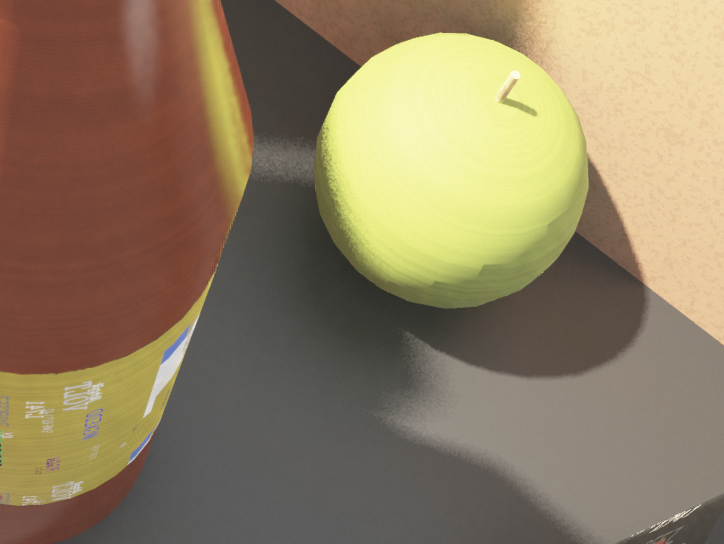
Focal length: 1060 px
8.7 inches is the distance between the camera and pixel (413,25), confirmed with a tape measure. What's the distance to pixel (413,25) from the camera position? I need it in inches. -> 8.7
